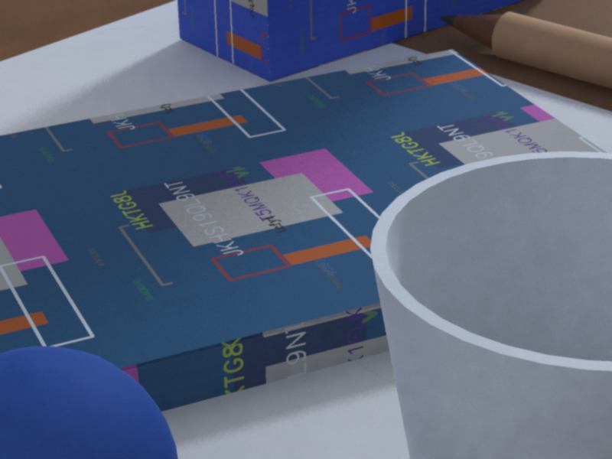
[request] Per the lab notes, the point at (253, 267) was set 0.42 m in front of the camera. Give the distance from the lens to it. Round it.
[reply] 0.42 m
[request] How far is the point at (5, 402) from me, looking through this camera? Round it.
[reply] about 0.29 m
